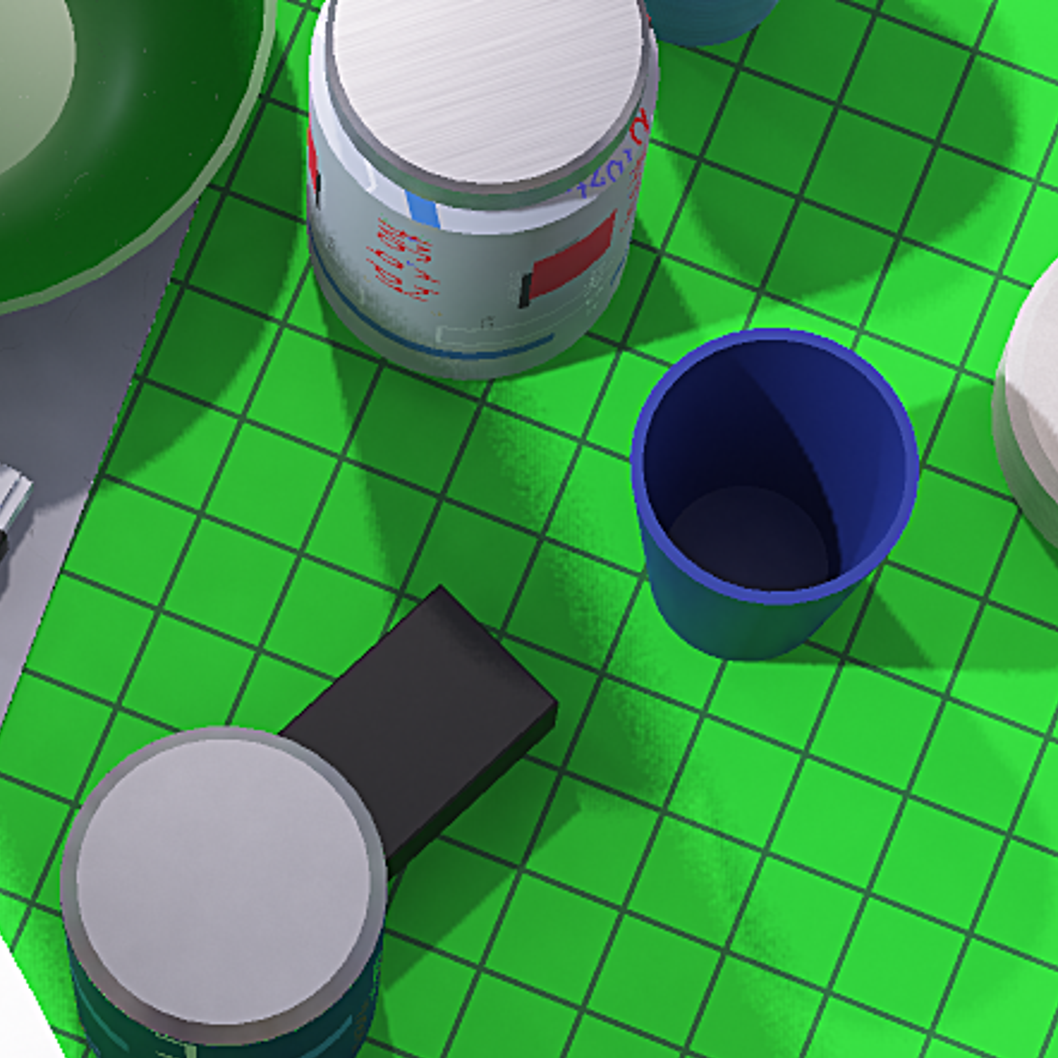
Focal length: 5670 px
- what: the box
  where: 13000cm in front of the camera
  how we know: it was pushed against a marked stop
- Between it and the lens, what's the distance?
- 13000cm can't be right. It looks like about 137cm.
